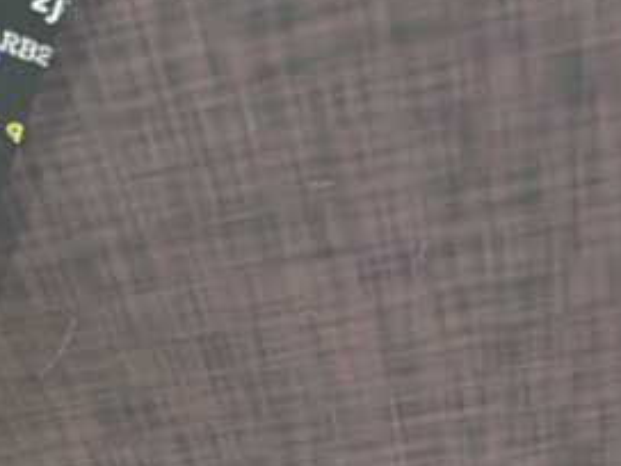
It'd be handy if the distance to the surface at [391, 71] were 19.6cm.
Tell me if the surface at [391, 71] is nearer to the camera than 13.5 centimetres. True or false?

false

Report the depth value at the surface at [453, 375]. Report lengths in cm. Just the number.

25.6

